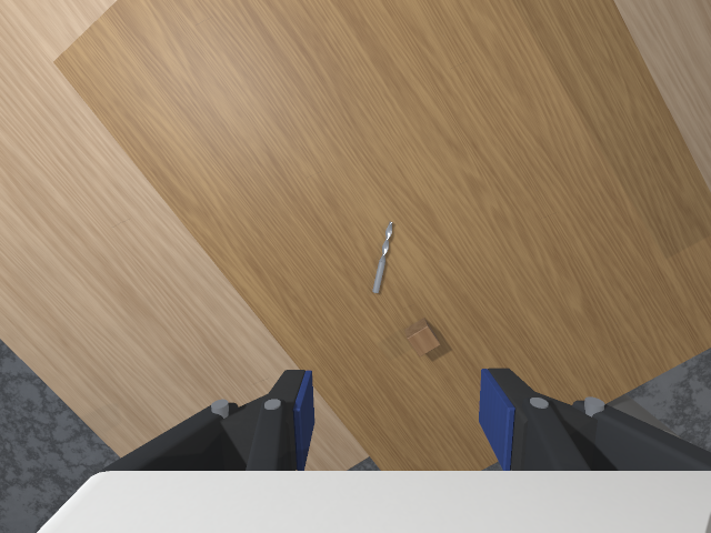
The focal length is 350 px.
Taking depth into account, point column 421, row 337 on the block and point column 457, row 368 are 6.8 cm apart.
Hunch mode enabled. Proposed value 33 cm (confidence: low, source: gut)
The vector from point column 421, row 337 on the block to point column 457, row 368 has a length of 6.8 cm.
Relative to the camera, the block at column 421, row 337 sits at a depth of 34.3 cm.
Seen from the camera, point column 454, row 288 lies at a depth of 35.5 cm.
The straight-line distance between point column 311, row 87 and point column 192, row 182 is 14.7 cm.
